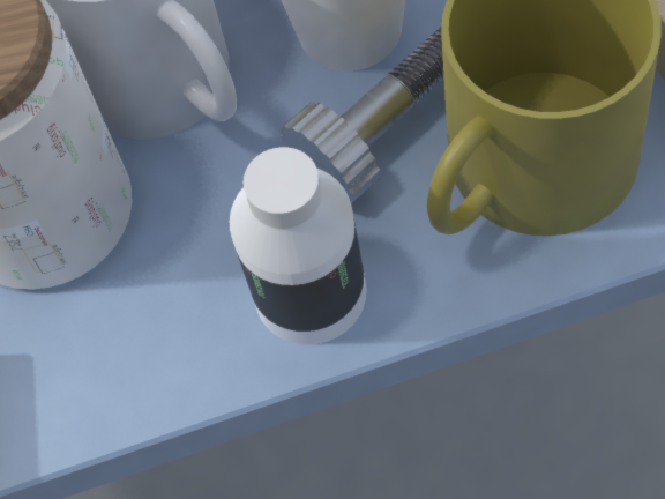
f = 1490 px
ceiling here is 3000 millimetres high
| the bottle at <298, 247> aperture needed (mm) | 49 |
